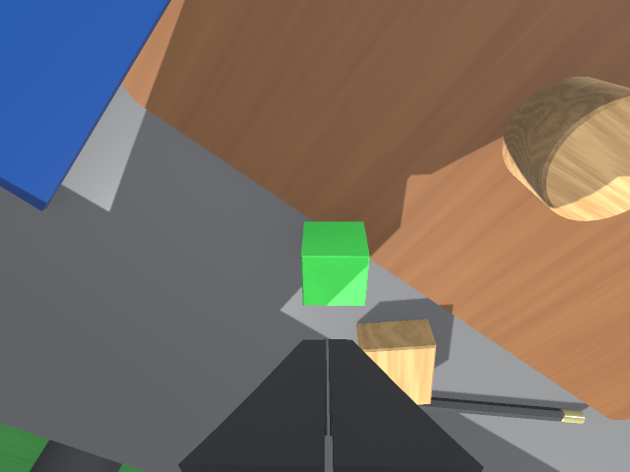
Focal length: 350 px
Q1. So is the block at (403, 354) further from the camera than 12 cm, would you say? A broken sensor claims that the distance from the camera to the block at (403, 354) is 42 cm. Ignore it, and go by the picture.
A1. yep

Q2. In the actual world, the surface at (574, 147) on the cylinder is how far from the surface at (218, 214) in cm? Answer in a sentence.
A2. It's about 12 cm.

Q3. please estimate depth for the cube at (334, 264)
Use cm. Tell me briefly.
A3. 13 cm, roughly.

